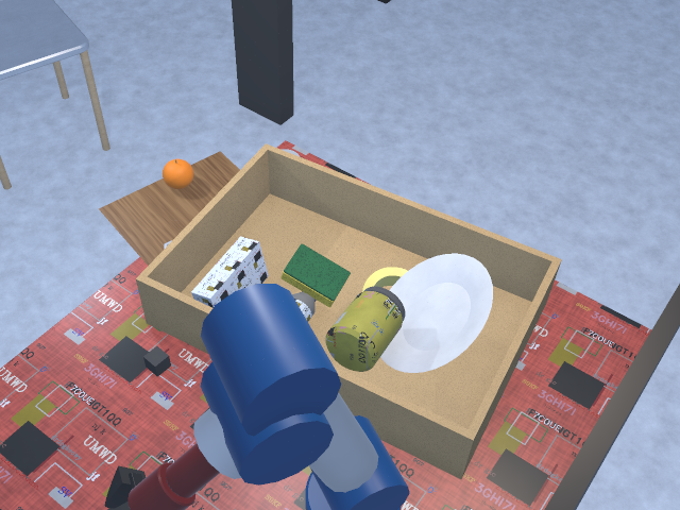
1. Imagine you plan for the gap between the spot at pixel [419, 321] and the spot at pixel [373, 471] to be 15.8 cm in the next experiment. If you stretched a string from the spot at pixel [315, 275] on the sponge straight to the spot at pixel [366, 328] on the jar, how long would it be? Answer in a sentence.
The direct distance between the spot at pixel [315, 275] on the sponge and the spot at pixel [366, 328] on the jar works out to 21 cm.
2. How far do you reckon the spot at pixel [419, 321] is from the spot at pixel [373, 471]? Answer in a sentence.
The Euclidean distance from the spot at pixel [419, 321] to the spot at pixel [373, 471] measures 31.3 cm.
